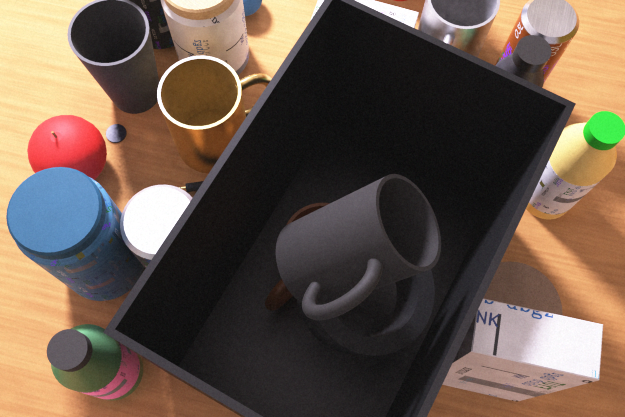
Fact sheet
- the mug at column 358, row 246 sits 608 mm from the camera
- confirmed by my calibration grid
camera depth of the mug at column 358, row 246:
608 mm.
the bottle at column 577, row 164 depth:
816 mm.
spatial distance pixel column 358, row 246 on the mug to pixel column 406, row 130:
320 mm.
